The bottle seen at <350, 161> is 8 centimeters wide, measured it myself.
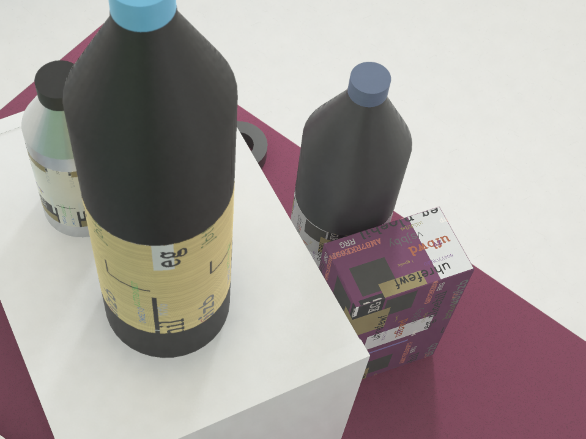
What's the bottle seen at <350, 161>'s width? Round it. 8 centimeters wide.
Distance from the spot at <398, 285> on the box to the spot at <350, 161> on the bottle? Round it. It comes to 11 centimeters.
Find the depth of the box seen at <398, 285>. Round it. The depth is 77 centimeters.
